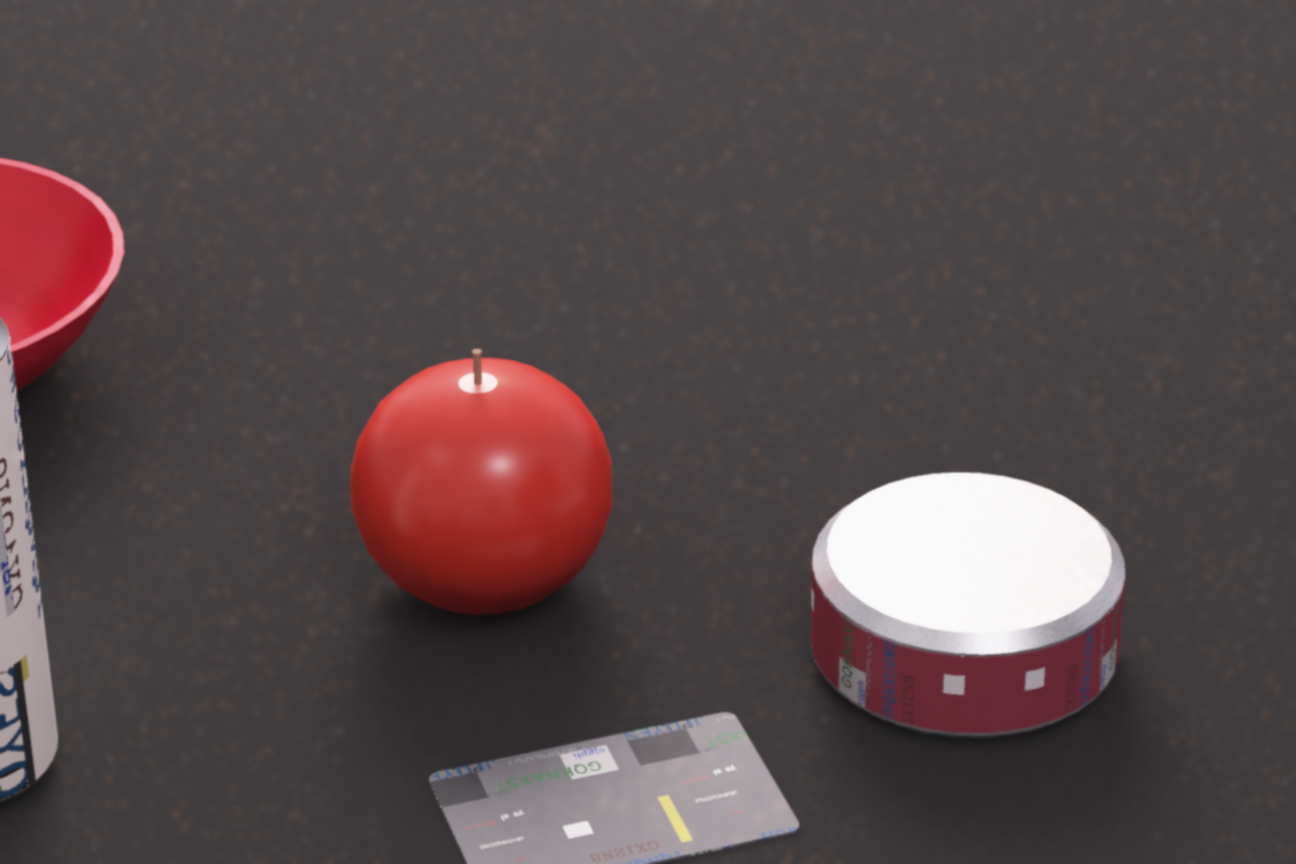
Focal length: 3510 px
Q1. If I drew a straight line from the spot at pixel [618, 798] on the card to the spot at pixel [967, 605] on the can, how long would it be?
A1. 106 mm.

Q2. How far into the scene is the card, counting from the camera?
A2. 921 mm.

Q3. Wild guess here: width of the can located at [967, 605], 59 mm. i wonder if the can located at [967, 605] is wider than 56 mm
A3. Yes.

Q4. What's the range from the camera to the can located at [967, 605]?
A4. 935 mm.

